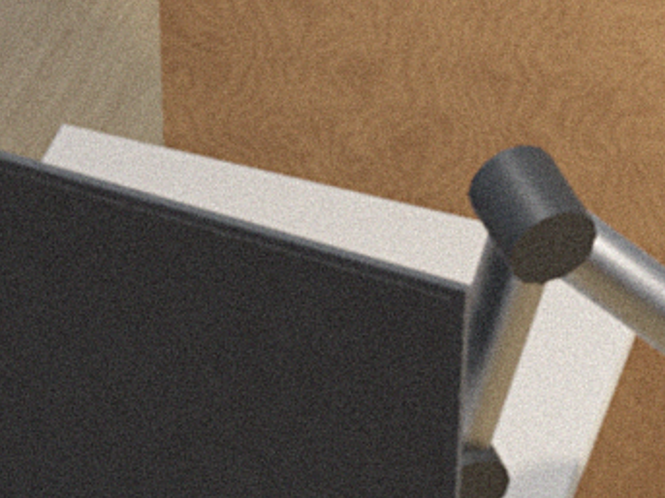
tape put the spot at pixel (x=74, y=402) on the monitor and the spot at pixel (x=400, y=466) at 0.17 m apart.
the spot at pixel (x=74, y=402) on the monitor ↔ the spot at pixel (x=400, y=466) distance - 0.17 m.
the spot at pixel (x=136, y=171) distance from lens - 2.12 m.
